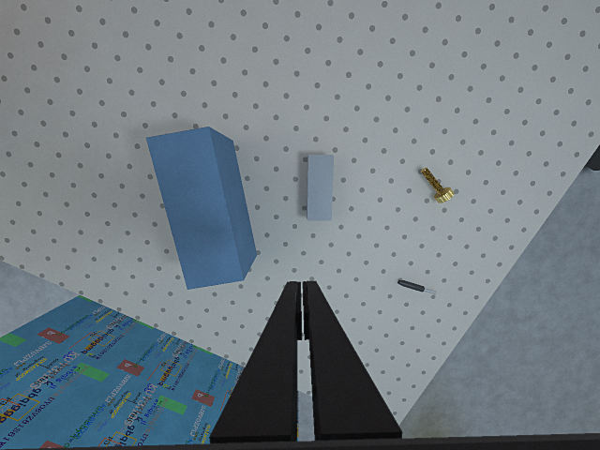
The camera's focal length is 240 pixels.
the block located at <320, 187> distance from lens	265 millimetres.
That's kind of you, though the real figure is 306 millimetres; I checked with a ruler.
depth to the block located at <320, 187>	306 millimetres.
